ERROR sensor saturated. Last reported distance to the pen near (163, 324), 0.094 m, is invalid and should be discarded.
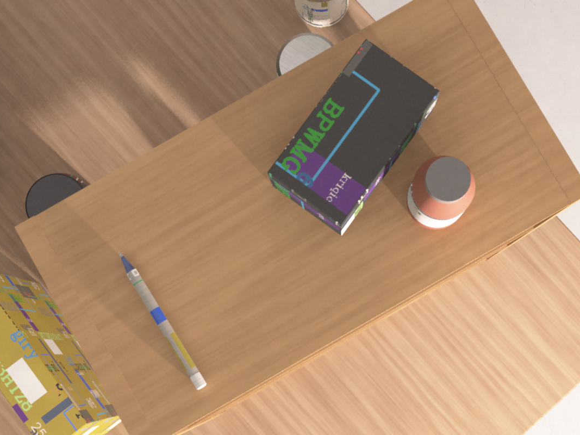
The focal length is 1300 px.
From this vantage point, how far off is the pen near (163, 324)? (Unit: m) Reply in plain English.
The pen near (163, 324) sits 0.976 m from the camera.
